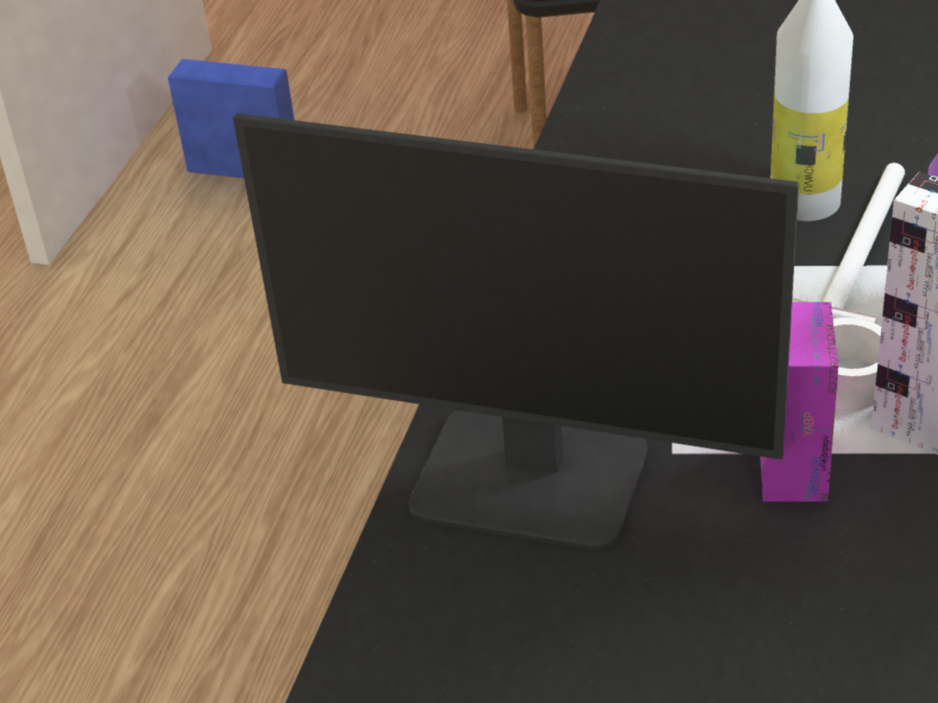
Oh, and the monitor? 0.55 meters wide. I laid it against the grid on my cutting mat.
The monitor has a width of 0.55 meters.
